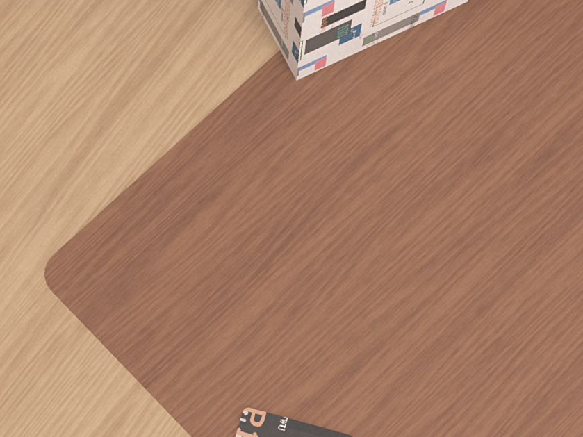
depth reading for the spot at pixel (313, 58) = 0.78 meters
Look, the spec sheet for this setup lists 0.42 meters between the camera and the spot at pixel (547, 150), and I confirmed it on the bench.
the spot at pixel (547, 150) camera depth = 0.42 meters
